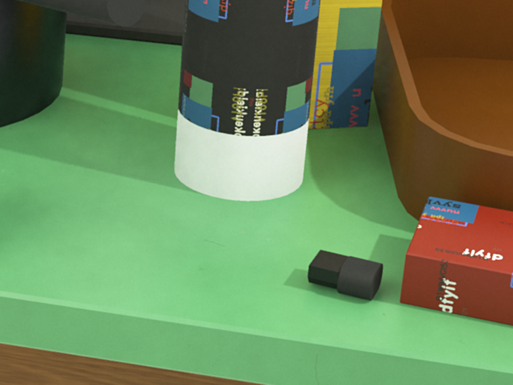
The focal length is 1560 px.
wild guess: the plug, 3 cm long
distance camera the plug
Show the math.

Real size ≈ 3.7 cm
Opposite edges: (308, 266), (380, 282)
Size in pixels = √((380 - 308)² + (282 - 266)²) = 74 px
Distance from the camera = focal length × real size / size in pixels = 1560 × 3.7 / 74 = 78.0 cm
